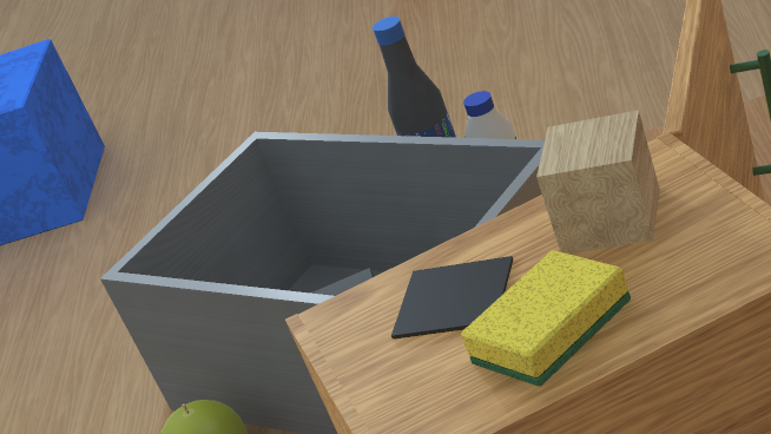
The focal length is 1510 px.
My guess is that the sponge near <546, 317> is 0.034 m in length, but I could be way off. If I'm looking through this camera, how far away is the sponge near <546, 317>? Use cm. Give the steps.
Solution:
Real size ≈ 9.6 cm
Opposite edges: (489, 369), (605, 264)
Size in pixels = √((605 − 489)² + (369 − 264)²) = 156 px
Depth = focal length × real size / size in pixels = 1510 × 9.6 / 156 = 92.9 cm
